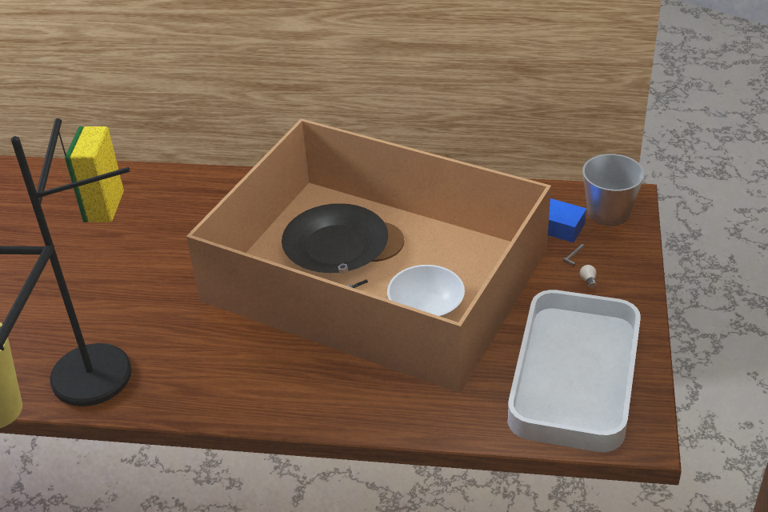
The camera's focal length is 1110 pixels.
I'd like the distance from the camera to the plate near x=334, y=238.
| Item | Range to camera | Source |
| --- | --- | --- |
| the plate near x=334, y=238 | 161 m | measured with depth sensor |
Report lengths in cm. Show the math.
161 m can't be right, so I'll go by the picture.
True span ≈ 15.4 cm
Edge pixels: (282, 238), (387, 238)
Apparent span = 387 - 282 = 105 px
Depth = focal length × true span / apparent span = 1110 × 15.4 / 105 = 162.8 cm
